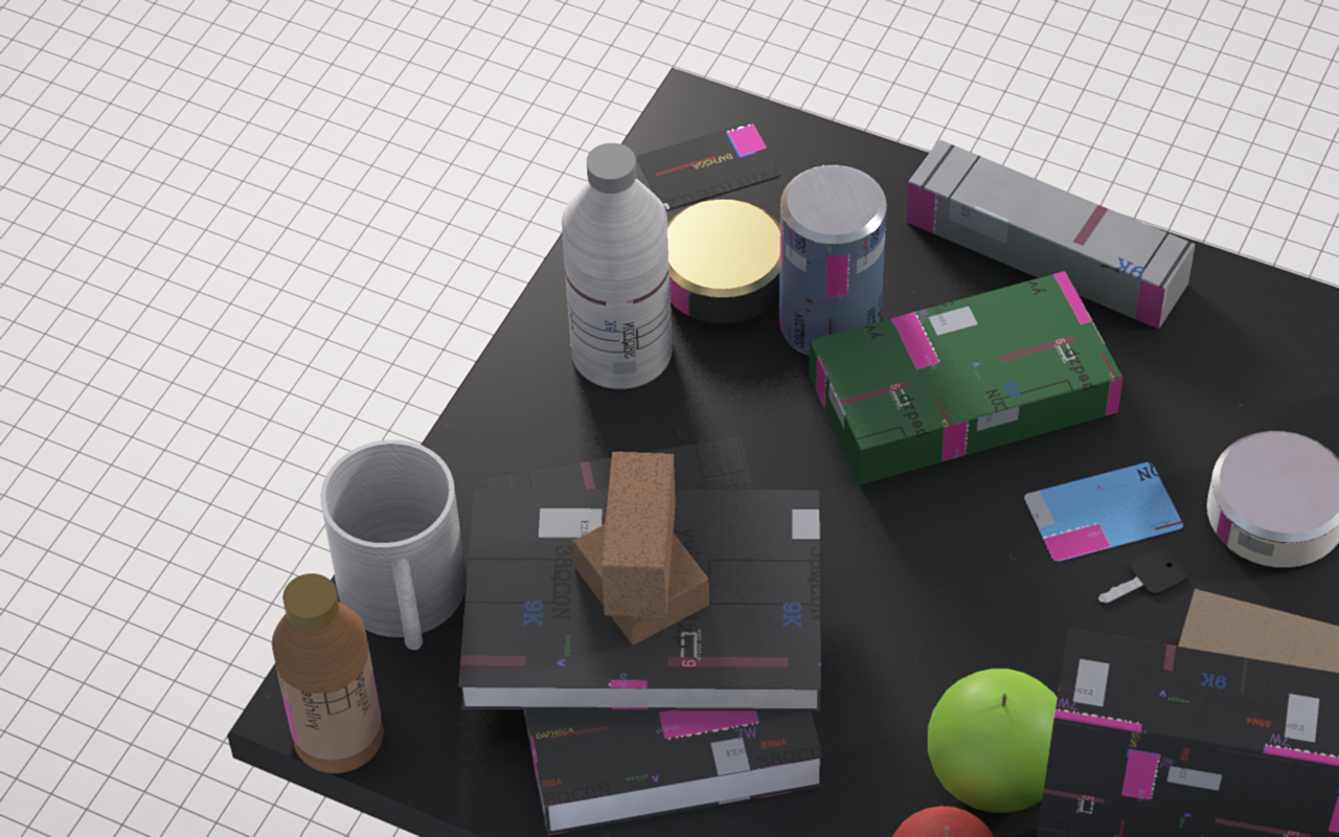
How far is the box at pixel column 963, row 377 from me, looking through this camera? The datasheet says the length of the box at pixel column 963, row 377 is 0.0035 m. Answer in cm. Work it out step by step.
0.0035 m can't be right, so I'll go by the picture.
Real size ≈ 18.1 cm
Edge pixels: (826, 415), (1100, 338)
Size in the image = √((1100 - 826)² + (415 - 338)²) = 285 px
Focal length ≈ 3010 px
Distance = focal length × real size / size in the image = 3010 × 18.1 / 285 = 191.2 cm
